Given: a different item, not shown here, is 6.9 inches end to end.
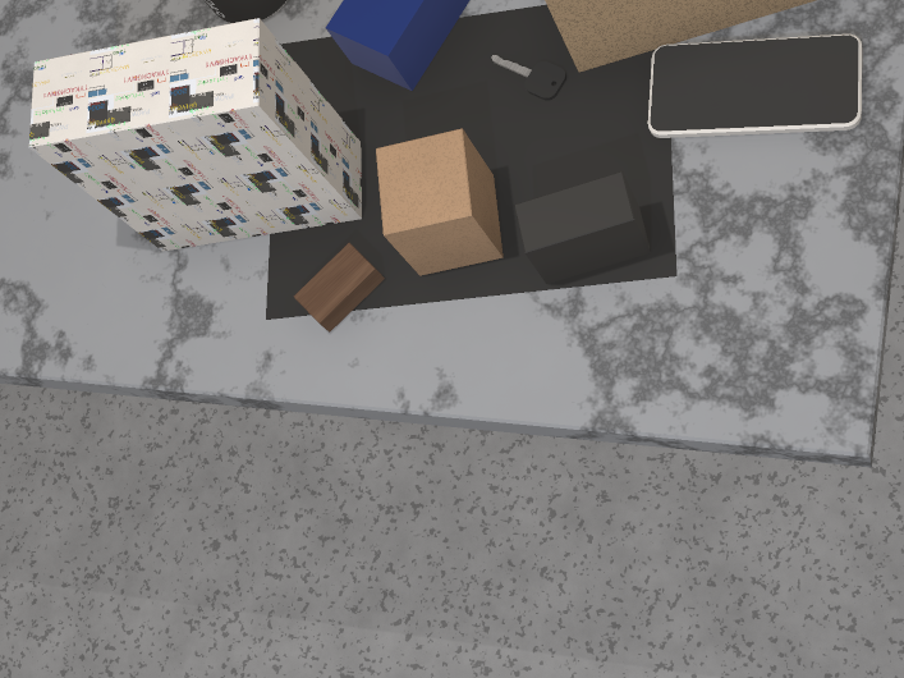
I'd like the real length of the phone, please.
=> around 5.7 inches
